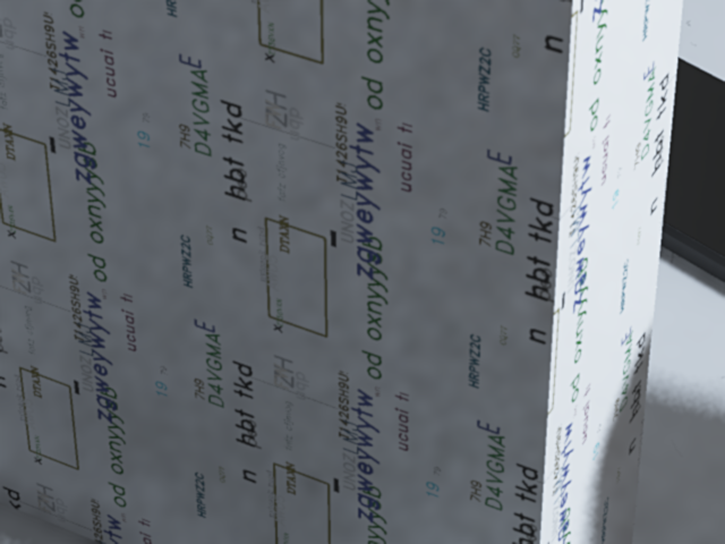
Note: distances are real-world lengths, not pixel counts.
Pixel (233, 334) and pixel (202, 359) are 0.5 inches apart.
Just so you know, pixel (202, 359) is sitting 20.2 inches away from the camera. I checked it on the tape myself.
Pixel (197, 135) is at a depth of 18.7 inches.
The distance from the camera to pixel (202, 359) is 20.2 inches.
